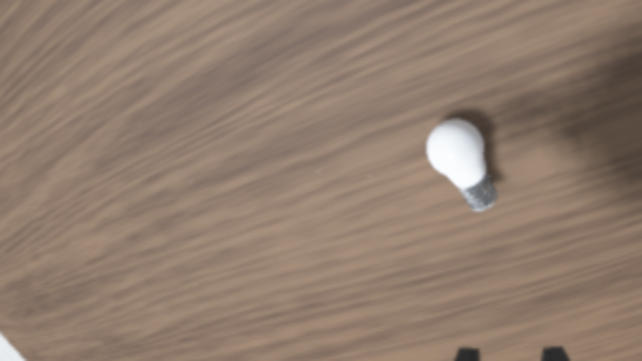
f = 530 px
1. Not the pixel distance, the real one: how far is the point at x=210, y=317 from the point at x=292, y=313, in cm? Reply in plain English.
The point at x=210, y=317 and the point at x=292, y=313 are 5.1 cm apart.
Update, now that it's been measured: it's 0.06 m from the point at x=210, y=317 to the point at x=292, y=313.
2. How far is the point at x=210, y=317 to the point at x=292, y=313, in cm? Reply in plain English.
The direct distance between the point at x=210, y=317 and the point at x=292, y=313 works out to 6 cm.
